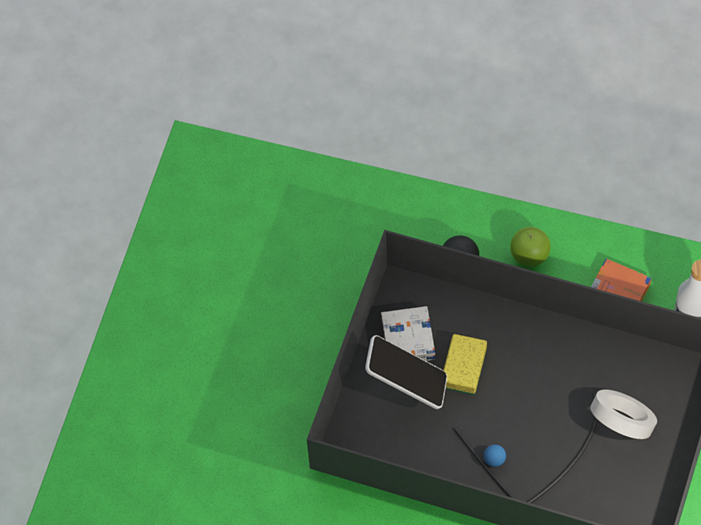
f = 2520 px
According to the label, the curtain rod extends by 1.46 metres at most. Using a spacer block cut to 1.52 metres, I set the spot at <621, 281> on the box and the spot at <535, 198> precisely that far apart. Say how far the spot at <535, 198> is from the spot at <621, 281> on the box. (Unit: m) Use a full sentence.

As the crow flies, the spot at <621, 281> on the box to the spot at <535, 198> is 1.52 metres.

